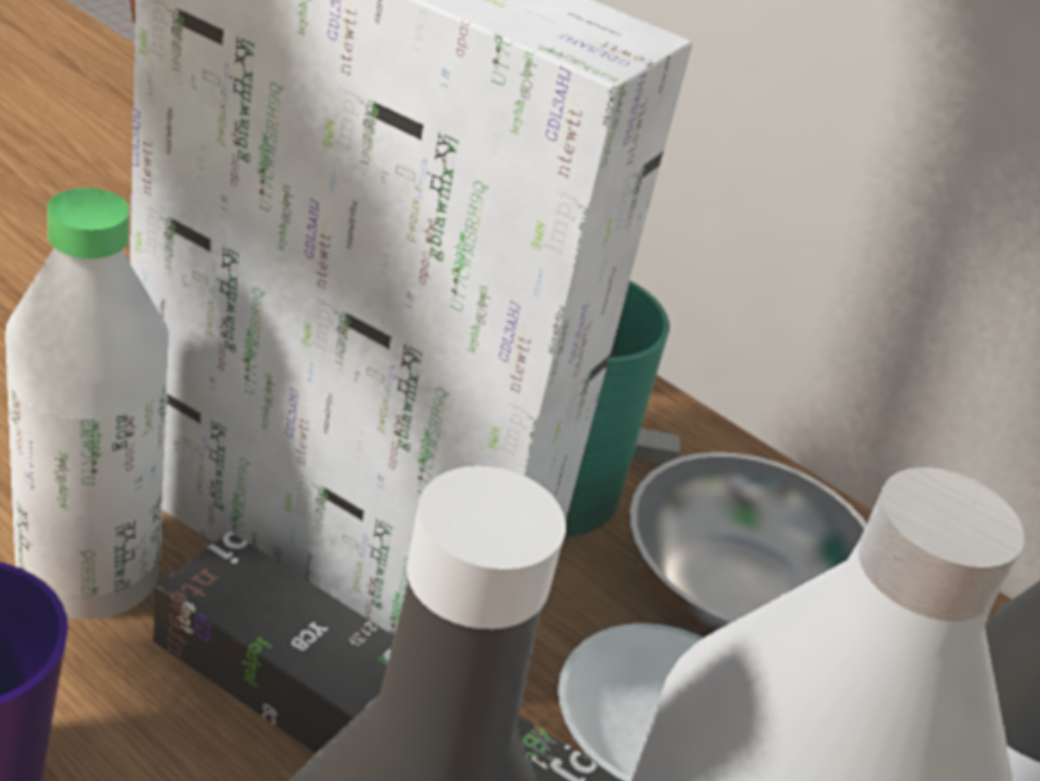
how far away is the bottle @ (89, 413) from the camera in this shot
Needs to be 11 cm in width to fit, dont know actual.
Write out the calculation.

Physical size ≈ 6.1 cm
Edges: (9, 403), (165, 403)
Apparent size = 165 - 9 = 156 px
Focal length ≈ 1470 px
Distance = focal length × physical size / apparent size = 1470 × 6.1 / 156 = 57.5 cm
